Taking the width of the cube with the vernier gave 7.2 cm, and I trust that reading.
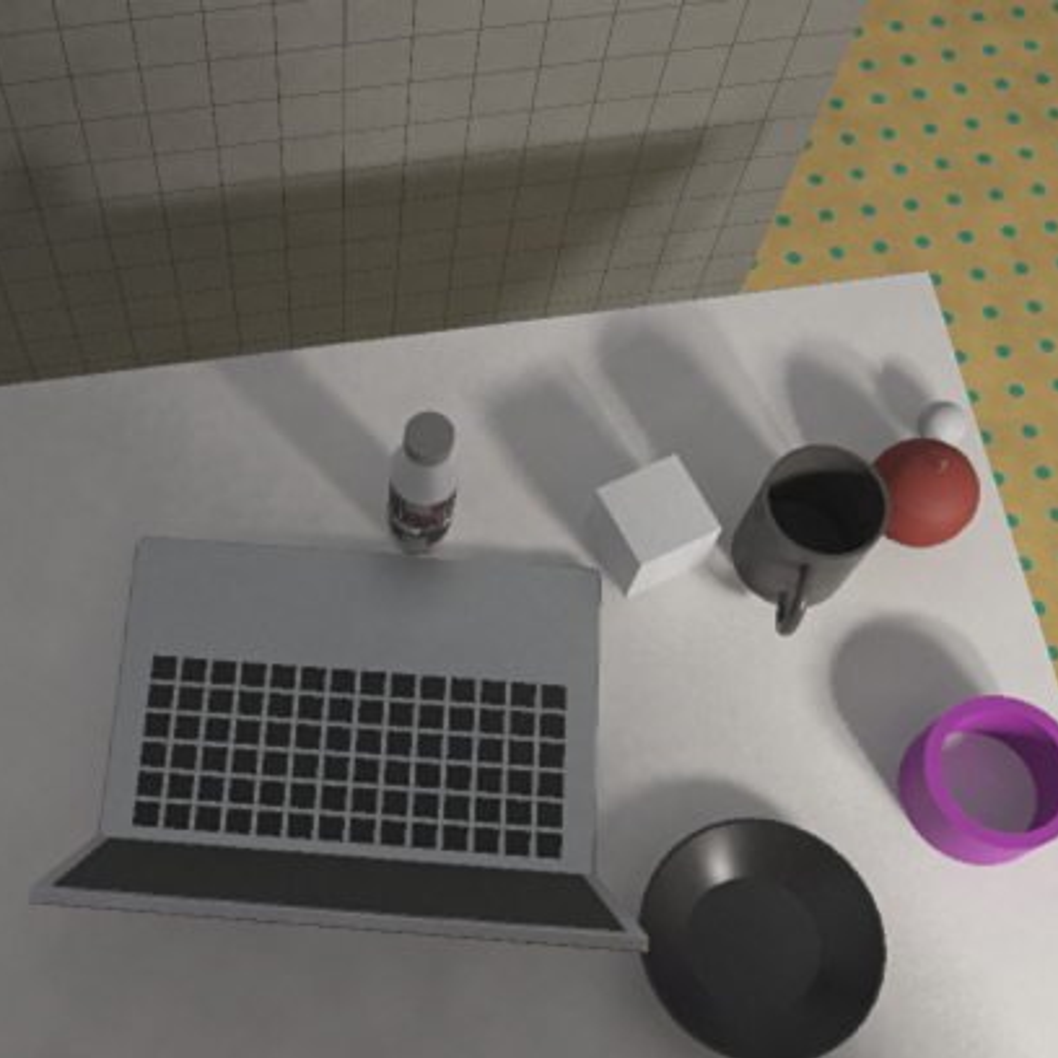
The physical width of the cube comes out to 7.2 cm.
